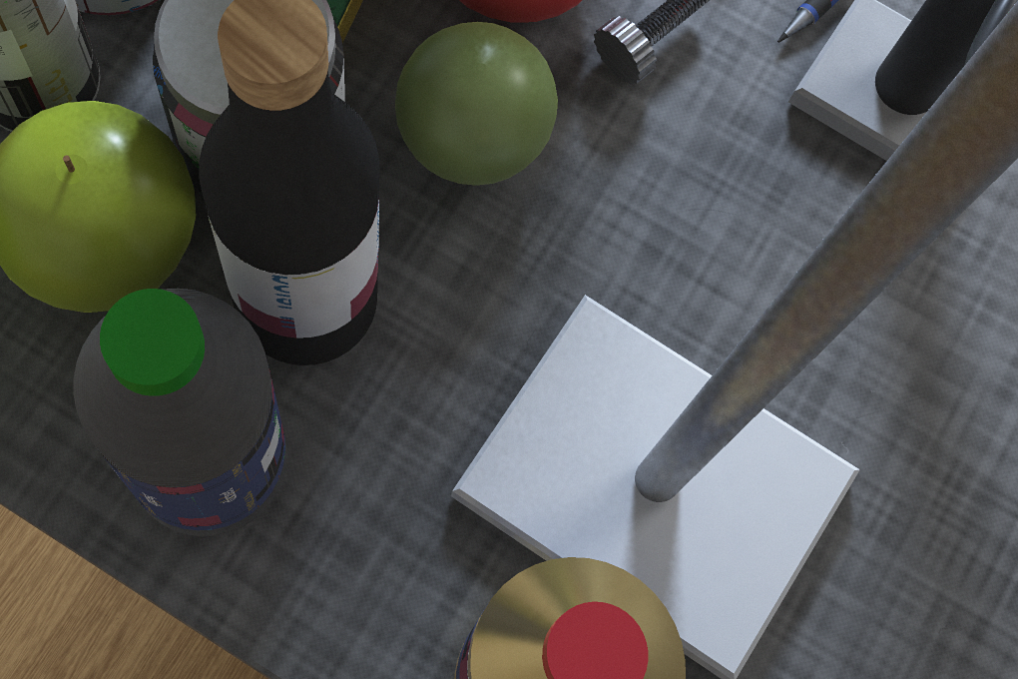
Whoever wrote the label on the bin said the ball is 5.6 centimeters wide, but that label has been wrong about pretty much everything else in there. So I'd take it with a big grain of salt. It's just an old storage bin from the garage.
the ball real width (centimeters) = 6.5
